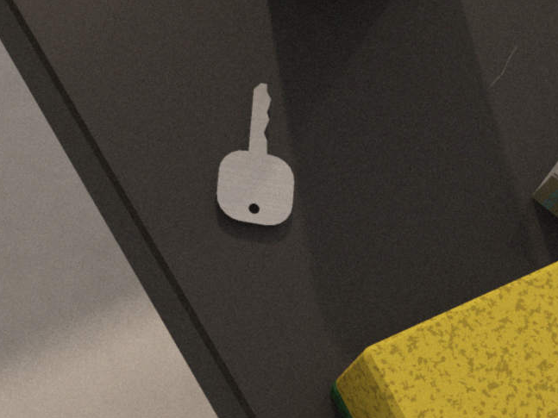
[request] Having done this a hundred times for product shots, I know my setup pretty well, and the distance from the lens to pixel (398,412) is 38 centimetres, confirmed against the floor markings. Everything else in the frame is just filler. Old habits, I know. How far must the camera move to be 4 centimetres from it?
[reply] 34 centimetres.
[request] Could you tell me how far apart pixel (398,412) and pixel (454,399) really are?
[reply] 1.4 centimetres.
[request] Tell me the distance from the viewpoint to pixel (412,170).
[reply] 43.9 centimetres.
